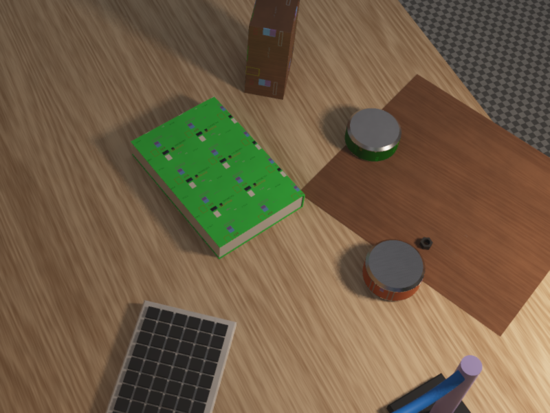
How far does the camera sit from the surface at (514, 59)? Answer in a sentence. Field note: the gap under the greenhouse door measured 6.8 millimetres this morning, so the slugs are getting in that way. I'd estimate 2780 millimetres.
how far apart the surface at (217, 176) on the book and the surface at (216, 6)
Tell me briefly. Around 382 millimetres.
